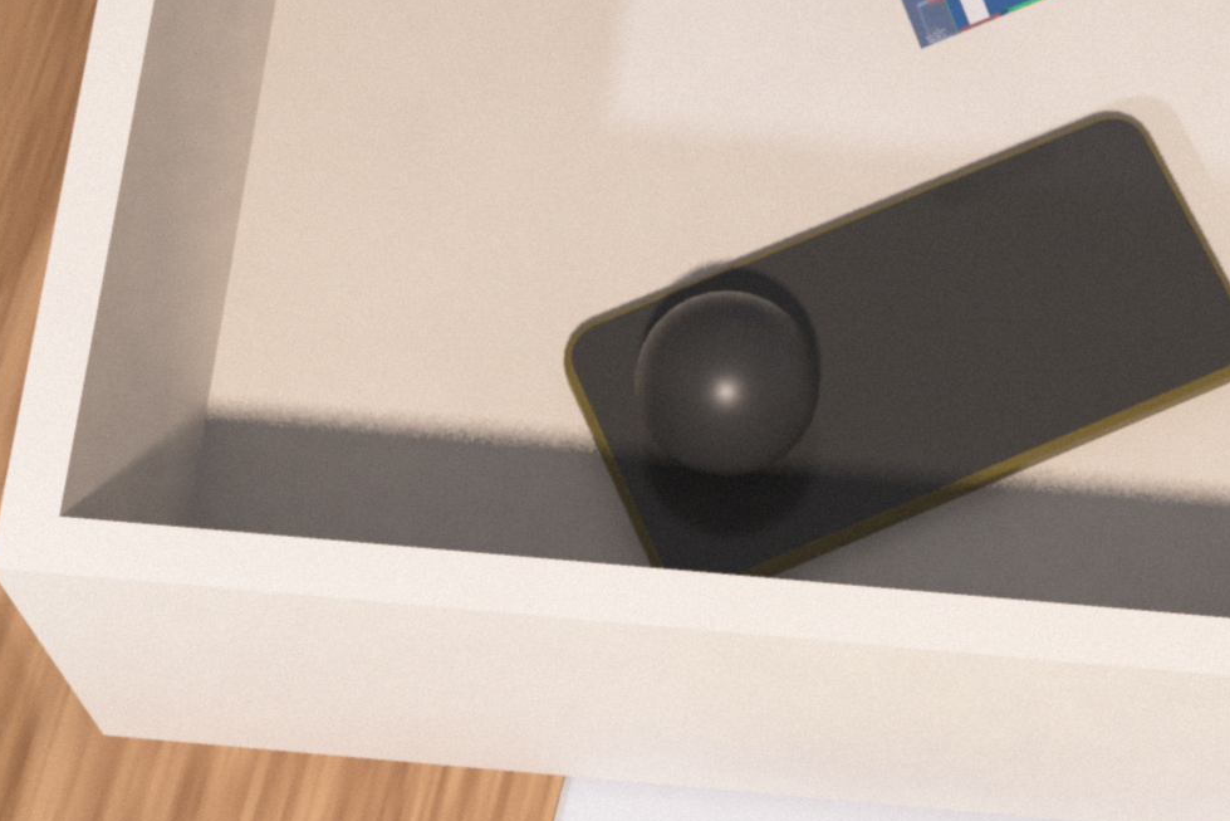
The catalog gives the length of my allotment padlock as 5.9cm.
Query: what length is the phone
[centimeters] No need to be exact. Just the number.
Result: 16
